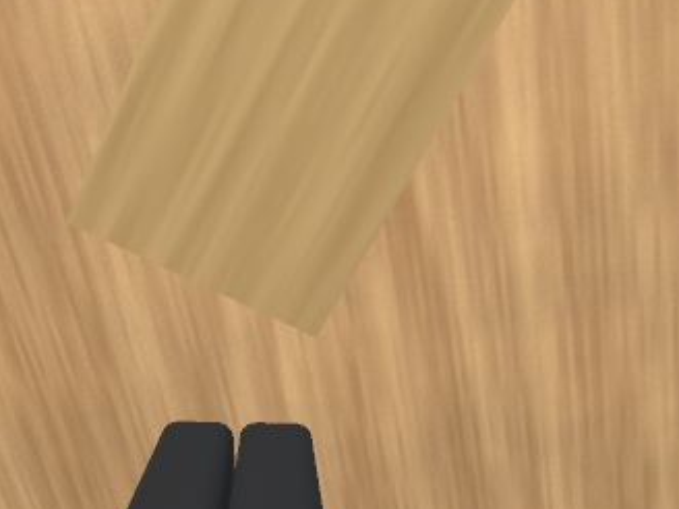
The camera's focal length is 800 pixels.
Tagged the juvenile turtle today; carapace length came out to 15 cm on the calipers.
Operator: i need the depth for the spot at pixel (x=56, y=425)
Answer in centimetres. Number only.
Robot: 21.8
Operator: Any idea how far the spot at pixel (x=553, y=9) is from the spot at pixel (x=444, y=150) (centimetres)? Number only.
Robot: 3.9
